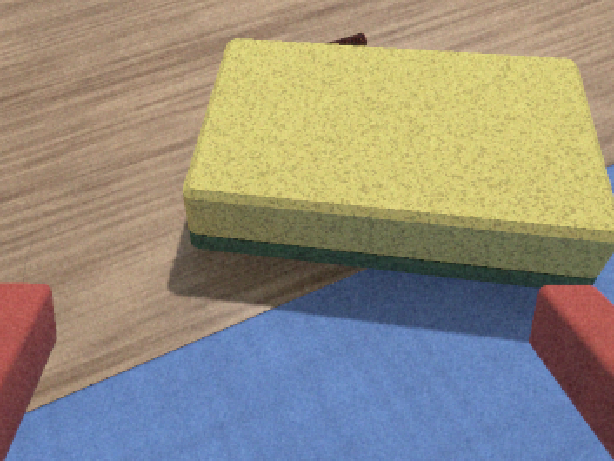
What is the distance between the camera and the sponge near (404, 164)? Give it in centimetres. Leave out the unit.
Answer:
18
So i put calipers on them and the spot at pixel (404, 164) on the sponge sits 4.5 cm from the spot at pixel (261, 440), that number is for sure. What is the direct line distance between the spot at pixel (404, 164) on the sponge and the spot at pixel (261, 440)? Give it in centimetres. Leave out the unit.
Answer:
4.5
